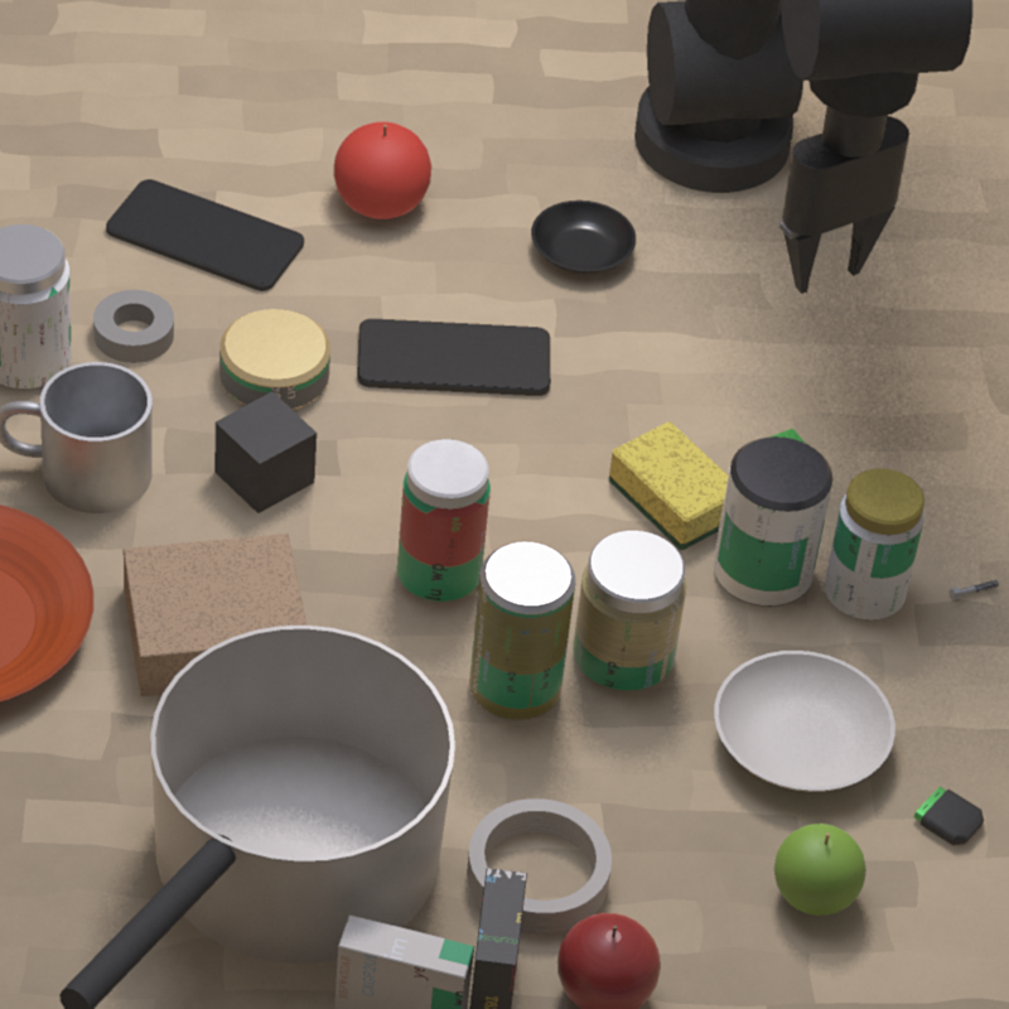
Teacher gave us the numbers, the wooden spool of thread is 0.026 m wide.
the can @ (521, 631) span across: 0.07 m
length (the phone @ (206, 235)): 0.15 m
